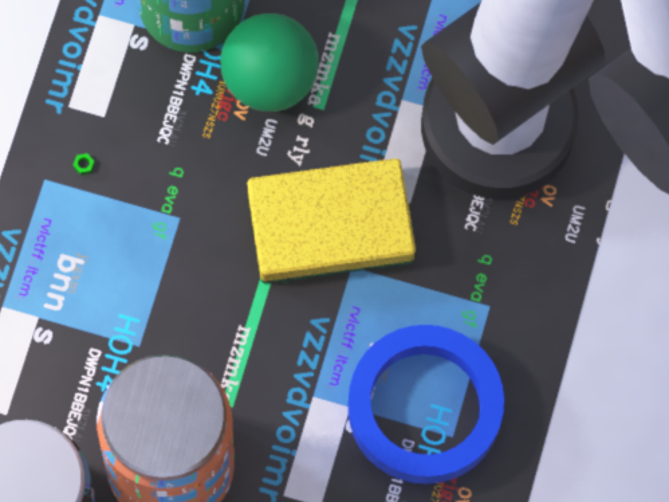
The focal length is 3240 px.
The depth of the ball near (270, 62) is 223cm.
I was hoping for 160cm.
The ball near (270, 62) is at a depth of 223cm.
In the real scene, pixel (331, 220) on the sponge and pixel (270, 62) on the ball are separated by 12cm, point to point.
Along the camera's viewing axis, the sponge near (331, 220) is 224cm out.
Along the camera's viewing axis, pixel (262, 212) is 224cm out.
